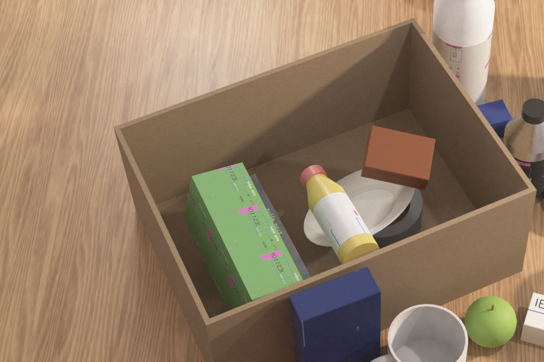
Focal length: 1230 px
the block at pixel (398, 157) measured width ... 0.08m
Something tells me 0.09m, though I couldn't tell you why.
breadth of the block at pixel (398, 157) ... 0.08m
